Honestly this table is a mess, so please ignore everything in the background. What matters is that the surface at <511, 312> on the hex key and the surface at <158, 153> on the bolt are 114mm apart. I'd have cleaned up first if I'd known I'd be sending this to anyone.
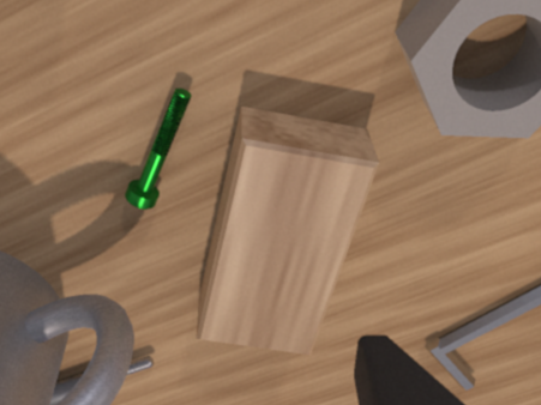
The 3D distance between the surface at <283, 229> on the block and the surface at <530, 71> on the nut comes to 67mm.
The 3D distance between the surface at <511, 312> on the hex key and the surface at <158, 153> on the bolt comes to 114mm.
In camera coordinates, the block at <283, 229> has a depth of 173mm.
